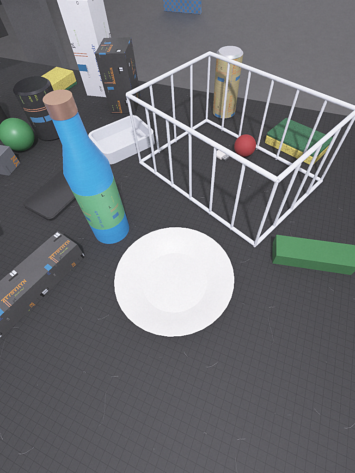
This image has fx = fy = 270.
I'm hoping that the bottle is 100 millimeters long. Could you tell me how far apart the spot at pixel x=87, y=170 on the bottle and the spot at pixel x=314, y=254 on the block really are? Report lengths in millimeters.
333
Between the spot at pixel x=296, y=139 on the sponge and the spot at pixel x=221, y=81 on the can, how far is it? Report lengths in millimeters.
197
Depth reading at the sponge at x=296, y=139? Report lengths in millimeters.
546
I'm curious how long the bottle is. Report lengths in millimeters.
231
